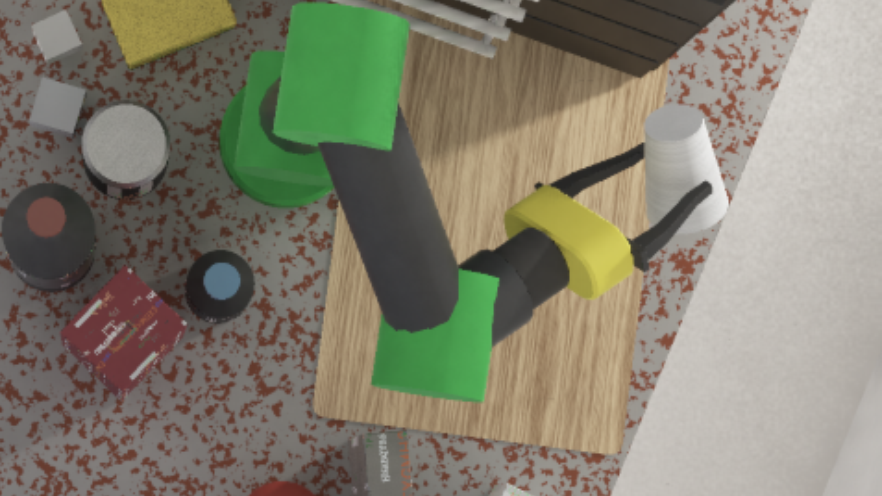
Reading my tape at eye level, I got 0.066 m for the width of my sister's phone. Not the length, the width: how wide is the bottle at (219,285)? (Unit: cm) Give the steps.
Distance from the camera ≈ 302.7 cm
Endpoints: (189, 271), (248, 301)
Size in the image = √((248 − 189)² + (301 − 271)²) = 66 px
Focal length ≈ 3620 px
Physical size = distance from the camera × size in the image / focal length = 302.7 × 66 / 3620 = 5.5 cm
